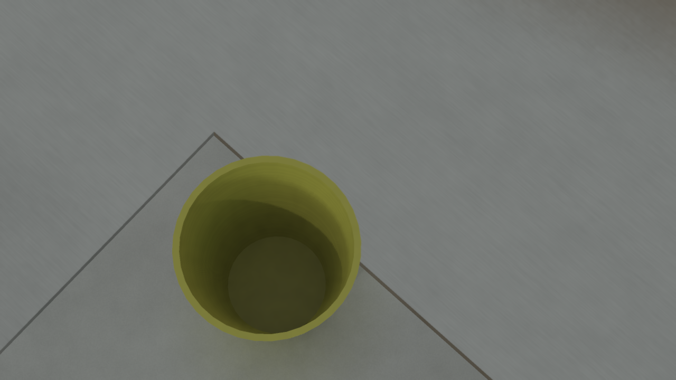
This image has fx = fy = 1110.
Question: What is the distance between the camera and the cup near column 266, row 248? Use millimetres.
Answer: The depth at the cup near column 266, row 248 is 582 mm.

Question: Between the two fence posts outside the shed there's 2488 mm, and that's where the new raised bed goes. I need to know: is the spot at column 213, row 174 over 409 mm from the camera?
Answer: yes

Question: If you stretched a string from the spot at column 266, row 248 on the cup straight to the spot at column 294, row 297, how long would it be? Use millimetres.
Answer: Between the spot at column 266, row 248 on the cup and the spot at column 294, row 297, the distance is 30 mm.

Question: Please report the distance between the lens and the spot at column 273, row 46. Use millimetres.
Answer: The spot at column 273, row 46 is at a depth of 1532 mm.

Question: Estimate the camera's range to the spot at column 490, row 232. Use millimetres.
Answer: Measured from the camera, the spot at column 490, row 232 is 1473 mm away.

